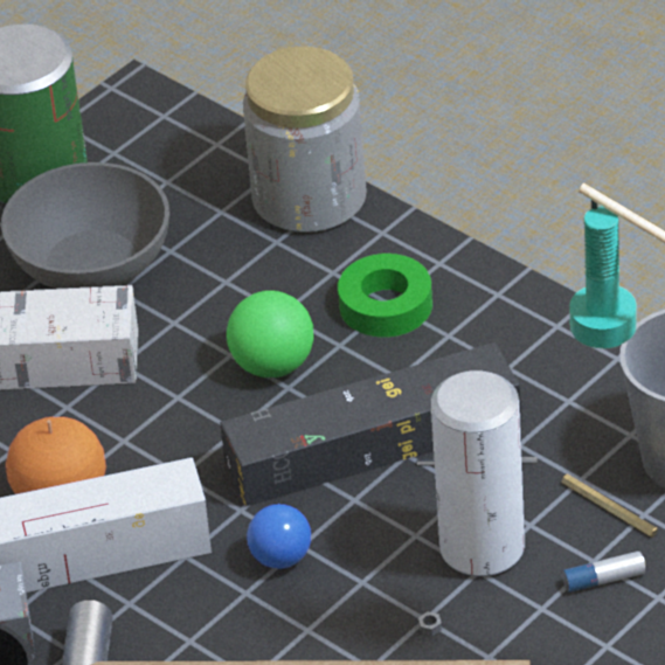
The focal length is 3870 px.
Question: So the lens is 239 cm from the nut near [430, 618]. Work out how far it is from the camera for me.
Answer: 239 cm

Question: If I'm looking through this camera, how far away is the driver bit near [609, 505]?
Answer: around 245 cm

